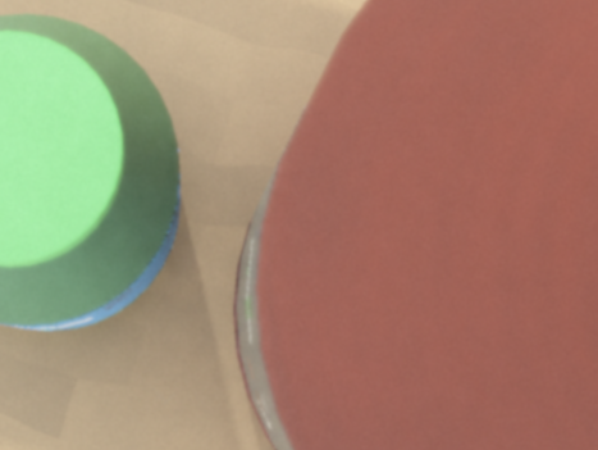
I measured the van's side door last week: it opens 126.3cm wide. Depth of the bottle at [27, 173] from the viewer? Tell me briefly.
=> Depth: 35.8cm.
